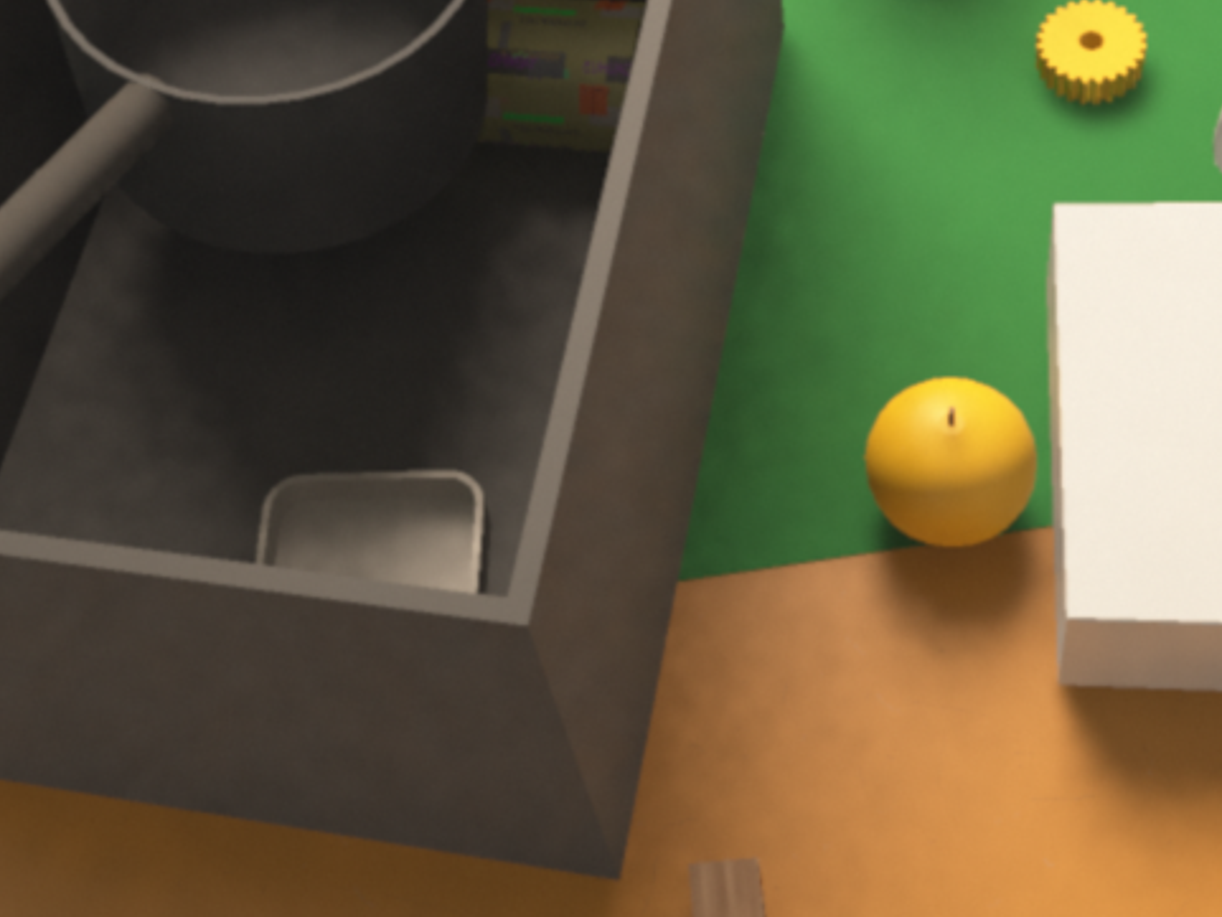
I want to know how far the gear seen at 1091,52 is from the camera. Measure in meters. It's roughly 0.925 meters from the lens.
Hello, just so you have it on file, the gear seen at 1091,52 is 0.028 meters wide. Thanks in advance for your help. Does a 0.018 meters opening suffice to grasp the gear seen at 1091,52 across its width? No
